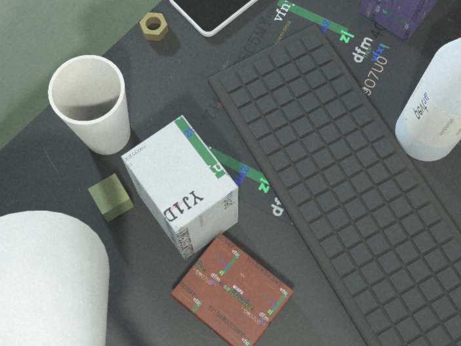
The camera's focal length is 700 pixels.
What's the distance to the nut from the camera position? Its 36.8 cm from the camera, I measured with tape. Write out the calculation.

Depth = 36.8 cm (from the question)
So the depth is 36.8 cm.
